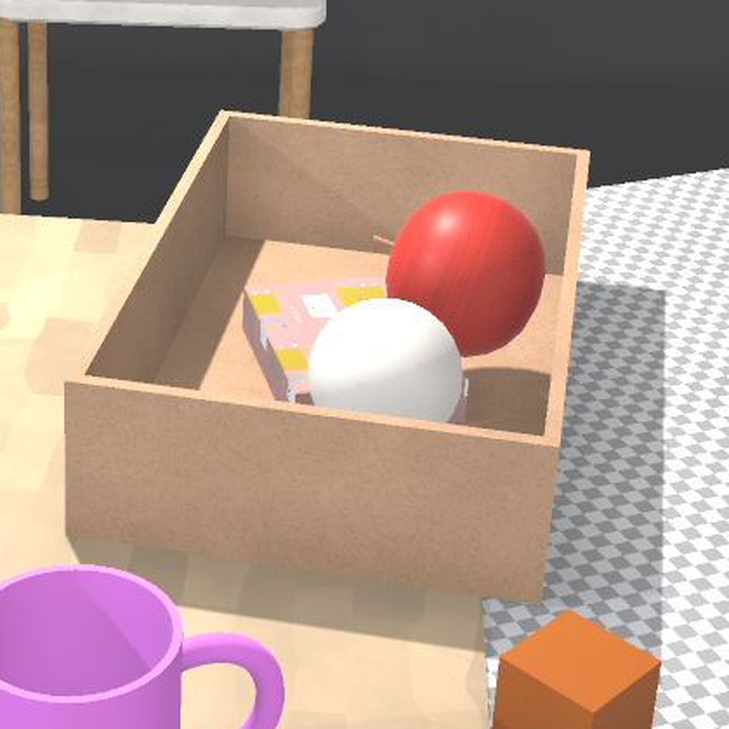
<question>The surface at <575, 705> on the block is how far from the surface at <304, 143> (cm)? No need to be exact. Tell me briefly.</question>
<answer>Straight line: 44 centimeters.</answer>
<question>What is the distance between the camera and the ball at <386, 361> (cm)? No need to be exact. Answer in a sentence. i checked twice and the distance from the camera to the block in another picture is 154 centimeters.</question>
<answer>That's 81 centimeters.</answer>
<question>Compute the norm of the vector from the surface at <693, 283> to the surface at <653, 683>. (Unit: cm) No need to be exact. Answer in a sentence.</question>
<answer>They're about 40 centimeters apart.</answer>
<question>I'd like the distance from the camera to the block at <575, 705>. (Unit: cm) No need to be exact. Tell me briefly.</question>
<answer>69 centimeters or so.</answer>
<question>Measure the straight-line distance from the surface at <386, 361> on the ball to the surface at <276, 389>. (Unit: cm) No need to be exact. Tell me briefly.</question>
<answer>12 centimeters or so.</answer>
